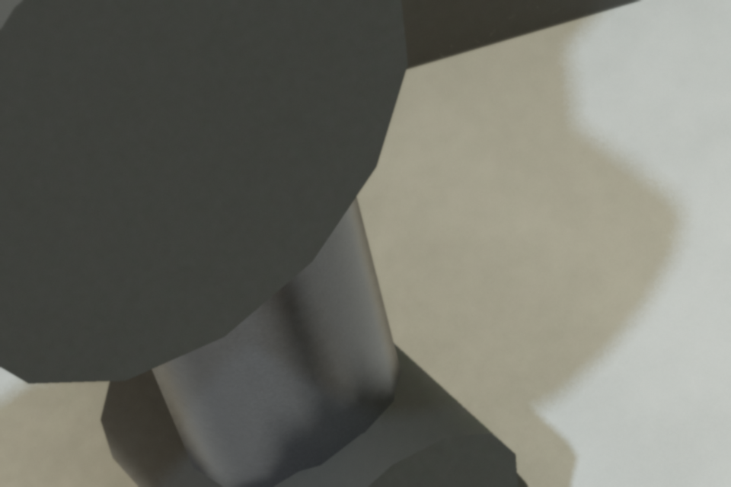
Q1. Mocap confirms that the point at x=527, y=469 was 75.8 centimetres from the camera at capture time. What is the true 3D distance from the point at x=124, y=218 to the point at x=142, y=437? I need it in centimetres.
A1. 31.5

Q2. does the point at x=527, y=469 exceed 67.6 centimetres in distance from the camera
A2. Yep

